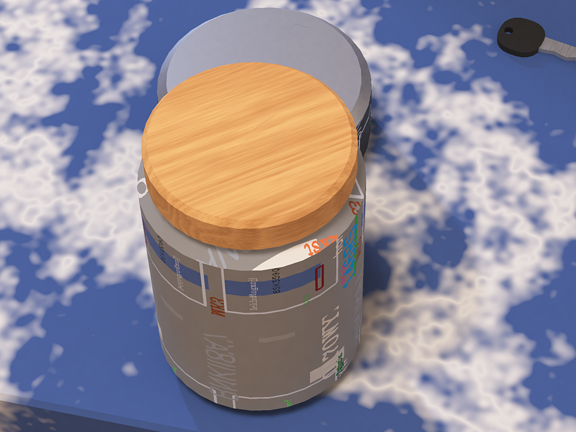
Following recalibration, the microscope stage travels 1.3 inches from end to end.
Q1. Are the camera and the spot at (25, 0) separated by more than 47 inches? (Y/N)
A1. N

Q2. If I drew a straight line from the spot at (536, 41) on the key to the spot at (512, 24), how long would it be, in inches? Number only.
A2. 0.6

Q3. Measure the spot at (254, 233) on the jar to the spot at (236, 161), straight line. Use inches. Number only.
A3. 1

